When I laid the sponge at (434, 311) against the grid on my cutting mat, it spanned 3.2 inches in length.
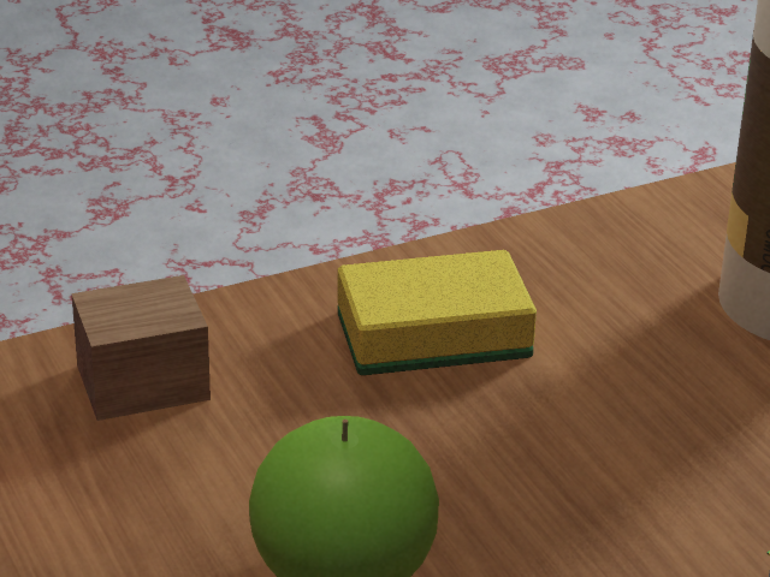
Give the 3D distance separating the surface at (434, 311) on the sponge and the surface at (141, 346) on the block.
4.8 inches
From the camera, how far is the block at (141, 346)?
31 inches
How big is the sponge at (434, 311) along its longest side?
3.2 inches
